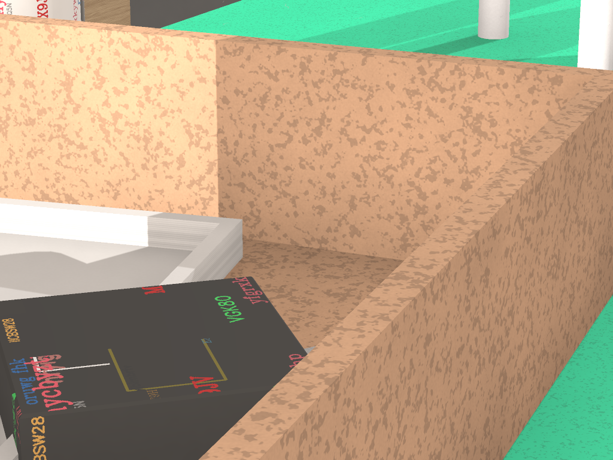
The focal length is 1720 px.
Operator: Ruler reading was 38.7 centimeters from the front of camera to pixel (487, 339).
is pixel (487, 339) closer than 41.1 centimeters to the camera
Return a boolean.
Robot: true
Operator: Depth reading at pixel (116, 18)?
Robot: about 392.1 centimeters
